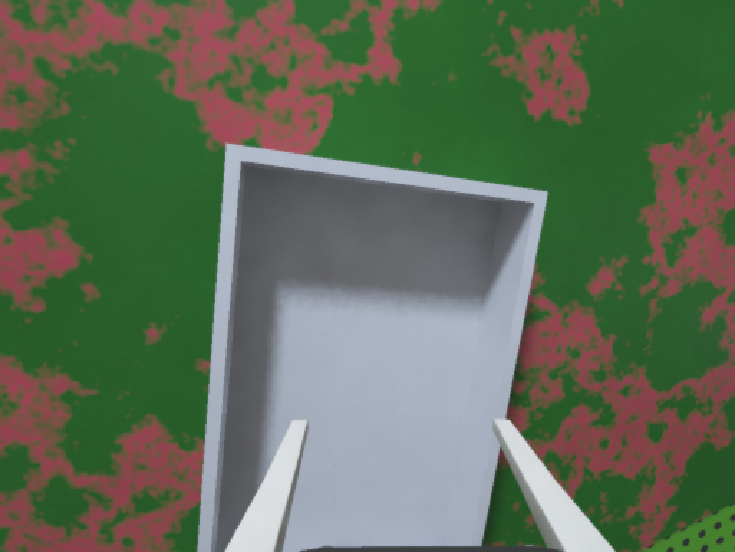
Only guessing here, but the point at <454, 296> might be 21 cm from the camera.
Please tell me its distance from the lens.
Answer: roughly 18.3 cm
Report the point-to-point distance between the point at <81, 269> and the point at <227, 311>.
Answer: roughly 6 cm
